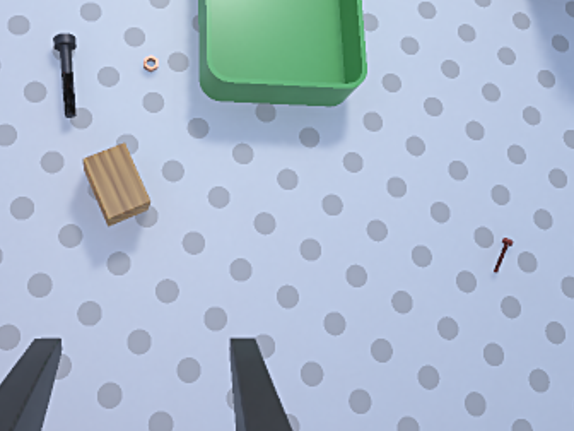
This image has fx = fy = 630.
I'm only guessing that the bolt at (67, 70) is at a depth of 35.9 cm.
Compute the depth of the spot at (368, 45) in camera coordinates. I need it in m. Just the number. 0.477
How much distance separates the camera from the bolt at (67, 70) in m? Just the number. 0.397
